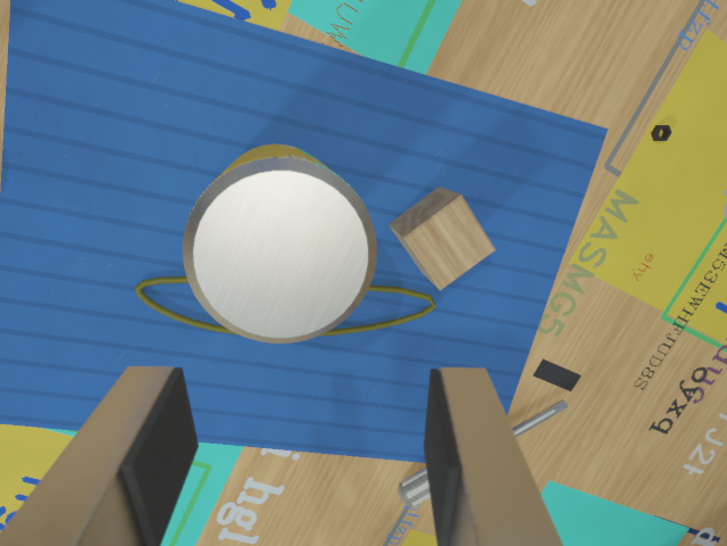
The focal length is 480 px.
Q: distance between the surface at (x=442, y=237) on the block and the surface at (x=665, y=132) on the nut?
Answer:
approx. 17.1 centimeters
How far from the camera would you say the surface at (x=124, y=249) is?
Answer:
approx. 27 centimeters
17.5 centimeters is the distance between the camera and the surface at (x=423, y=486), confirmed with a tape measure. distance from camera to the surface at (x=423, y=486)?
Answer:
17.5 centimeters
